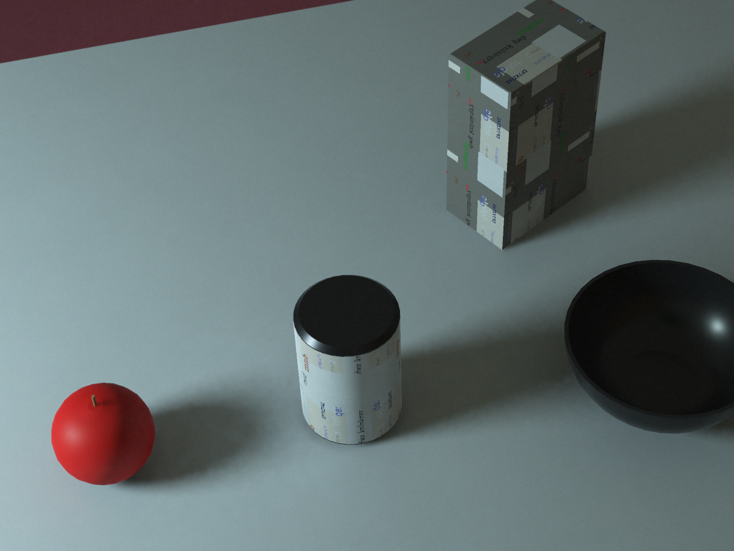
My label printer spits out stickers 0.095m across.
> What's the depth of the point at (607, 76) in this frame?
around 1.318m
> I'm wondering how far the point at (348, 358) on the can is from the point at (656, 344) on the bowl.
around 0.265m
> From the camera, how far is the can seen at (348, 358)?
around 0.97m
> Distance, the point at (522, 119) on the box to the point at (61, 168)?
around 0.422m
